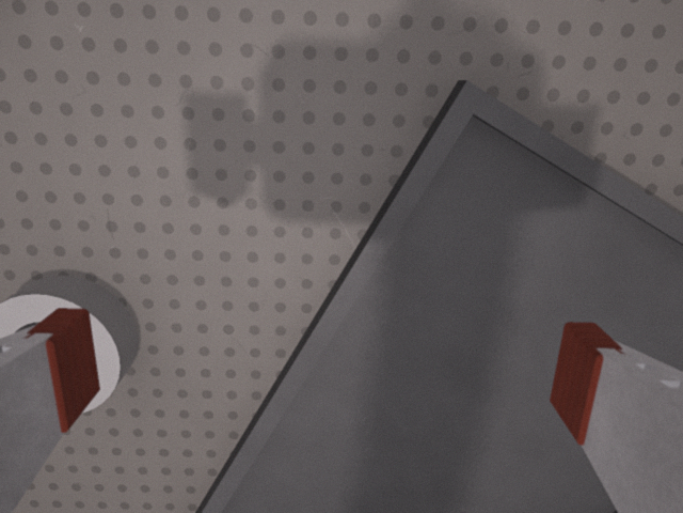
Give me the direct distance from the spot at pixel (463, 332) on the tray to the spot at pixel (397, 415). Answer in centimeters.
5 centimeters
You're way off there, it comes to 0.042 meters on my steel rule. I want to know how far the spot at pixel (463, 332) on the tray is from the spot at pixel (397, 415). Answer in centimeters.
4.2 centimeters
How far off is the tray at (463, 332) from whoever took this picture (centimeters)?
18 centimeters
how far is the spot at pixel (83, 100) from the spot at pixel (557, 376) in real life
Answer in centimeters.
15.2 centimeters
